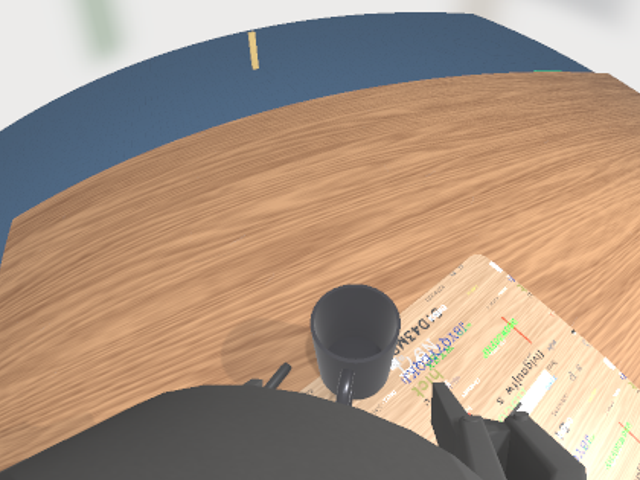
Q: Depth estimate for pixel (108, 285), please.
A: 0.42 m
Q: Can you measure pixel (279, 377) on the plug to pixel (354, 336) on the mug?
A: 0.08 m
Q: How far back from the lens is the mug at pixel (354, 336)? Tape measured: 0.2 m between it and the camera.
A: 0.2 m
